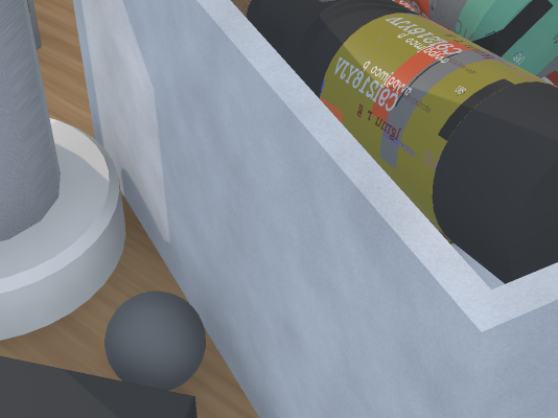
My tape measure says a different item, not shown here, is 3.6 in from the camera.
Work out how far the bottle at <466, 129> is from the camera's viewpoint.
12.8 in
